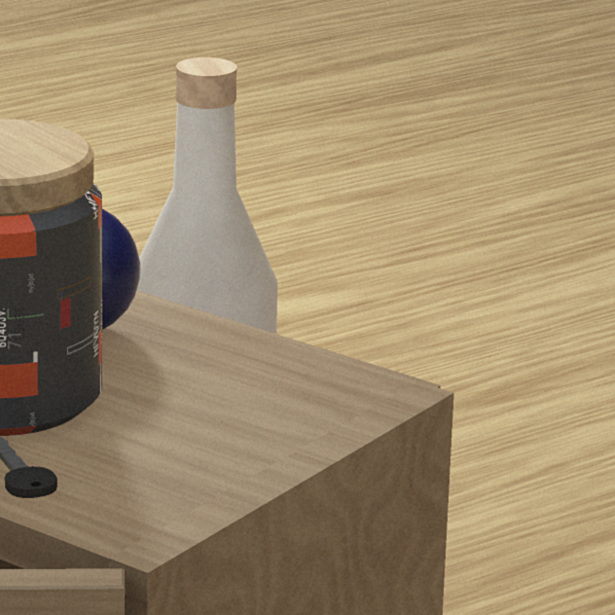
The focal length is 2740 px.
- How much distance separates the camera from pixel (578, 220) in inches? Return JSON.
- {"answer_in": 79.4}
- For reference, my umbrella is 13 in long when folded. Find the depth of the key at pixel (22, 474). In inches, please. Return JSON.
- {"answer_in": 40.4}
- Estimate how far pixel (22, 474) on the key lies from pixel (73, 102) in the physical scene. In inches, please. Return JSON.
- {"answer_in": 48.7}
